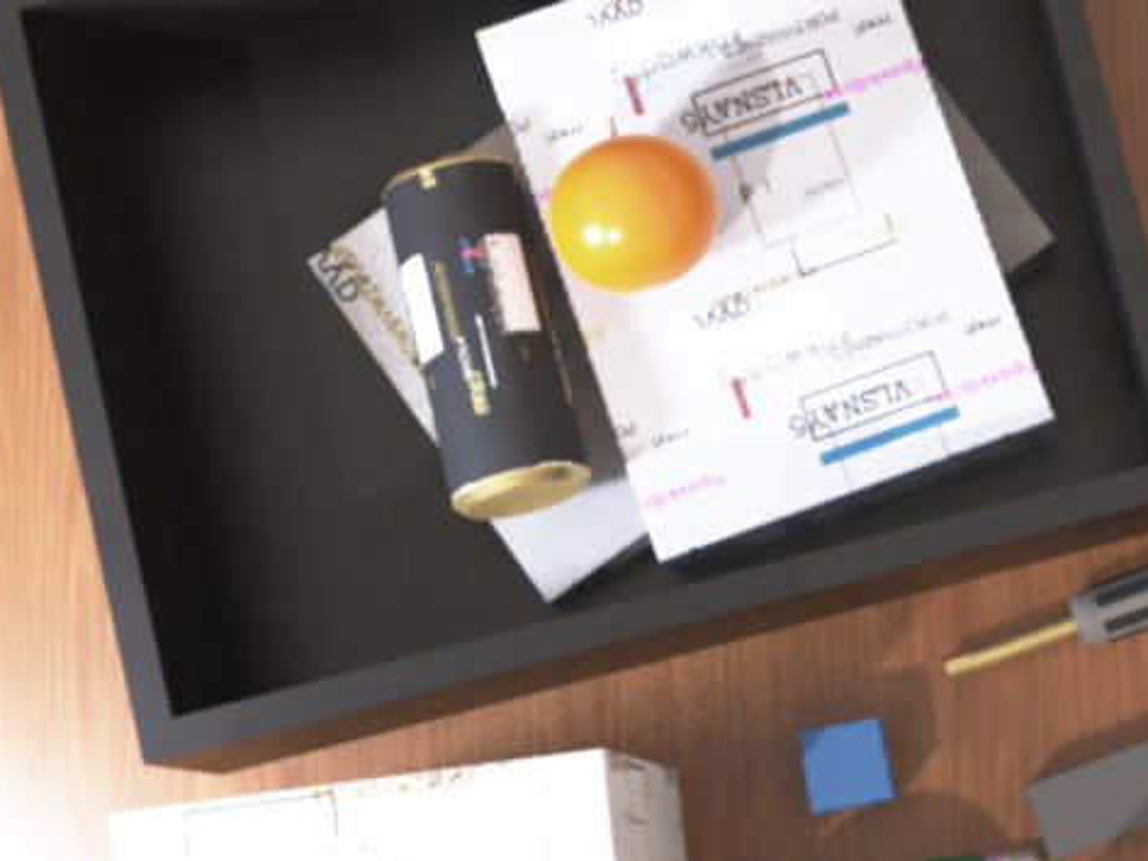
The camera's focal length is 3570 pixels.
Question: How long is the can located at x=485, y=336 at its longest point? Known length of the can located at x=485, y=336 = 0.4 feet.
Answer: Using the given value, 0.4 feet.

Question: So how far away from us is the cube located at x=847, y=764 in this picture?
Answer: It's 3.9 feet away.

